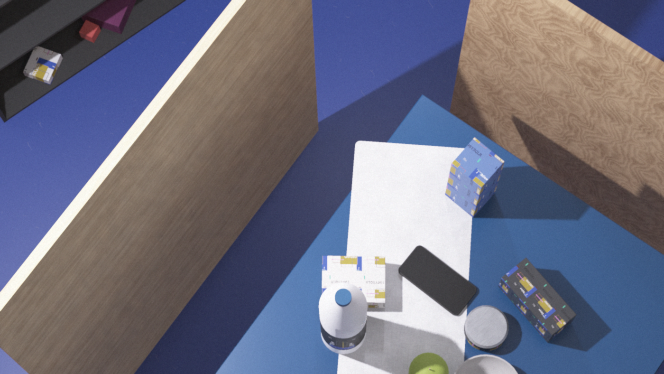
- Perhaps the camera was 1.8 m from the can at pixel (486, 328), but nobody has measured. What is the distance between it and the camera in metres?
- ~3.08 m
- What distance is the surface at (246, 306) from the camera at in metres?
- ~3.9 m
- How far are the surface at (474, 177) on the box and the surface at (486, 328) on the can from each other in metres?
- ~0.31 m
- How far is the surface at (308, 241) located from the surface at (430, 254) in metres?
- ~0.83 m
